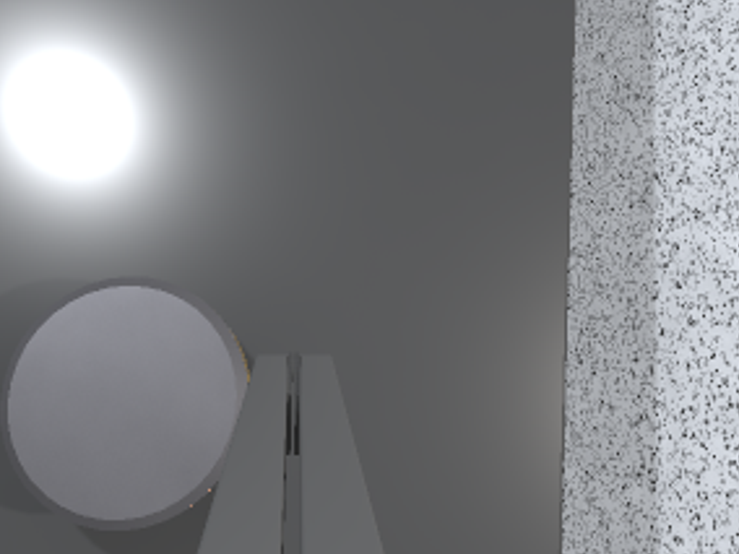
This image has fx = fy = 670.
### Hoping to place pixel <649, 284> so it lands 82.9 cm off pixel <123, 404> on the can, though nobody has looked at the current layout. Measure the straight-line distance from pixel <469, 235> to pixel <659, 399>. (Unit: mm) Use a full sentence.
In the real scene, pixel <469, 235> and pixel <659, 399> are separated by 659 mm, point to point.

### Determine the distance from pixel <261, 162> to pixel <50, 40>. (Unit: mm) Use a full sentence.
Measured in 3D, the distance from pixel <261, 162> to pixel <50, 40> is 109 mm.

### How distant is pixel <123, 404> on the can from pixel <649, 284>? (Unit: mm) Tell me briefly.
Straight-line distance, pixel <123, 404> on the can to pixel <649, 284>: 803 mm.

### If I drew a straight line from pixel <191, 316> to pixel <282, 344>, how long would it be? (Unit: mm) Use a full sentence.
As the crow flies, pixel <191, 316> to pixel <282, 344> is 49 mm.

